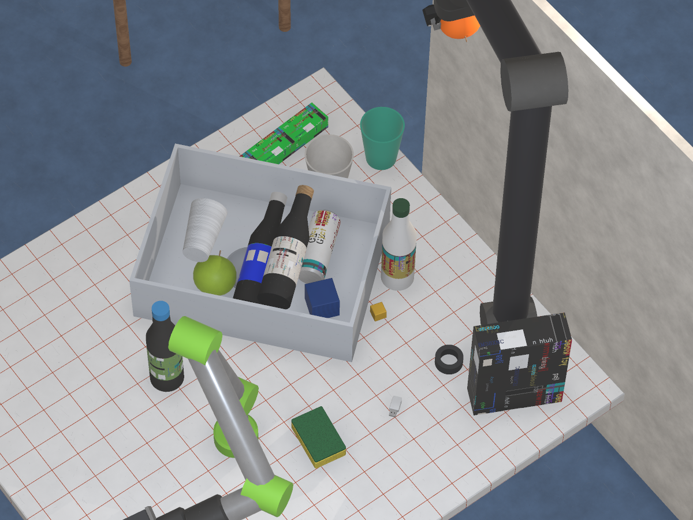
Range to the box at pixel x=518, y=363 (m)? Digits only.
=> 4.34
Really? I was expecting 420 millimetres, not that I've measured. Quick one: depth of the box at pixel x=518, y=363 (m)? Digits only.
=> 4.34
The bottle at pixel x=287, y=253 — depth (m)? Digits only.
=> 4.49
